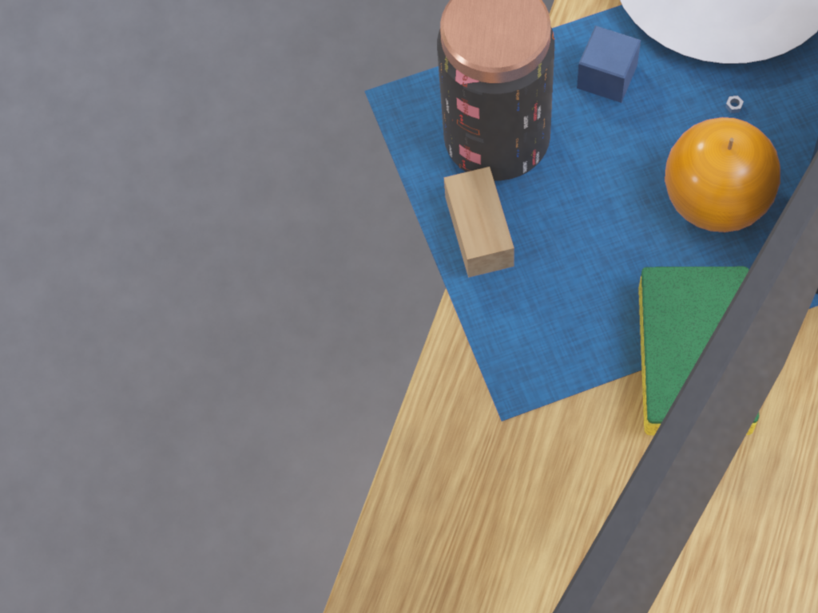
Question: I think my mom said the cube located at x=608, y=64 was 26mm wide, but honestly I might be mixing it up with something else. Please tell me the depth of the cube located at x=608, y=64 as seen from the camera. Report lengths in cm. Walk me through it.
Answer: Actual span ≈ 3.5 cm
Opposite edges: (582, 55), (634, 72)
Apparent span = √((634 − 582)² + (72 − 55)²) = 55 px
Focal length ≈ 1550 px
Distance = focal length × actual span / apparent span = 1550 × 3.5 / 55 = 98.6 cm
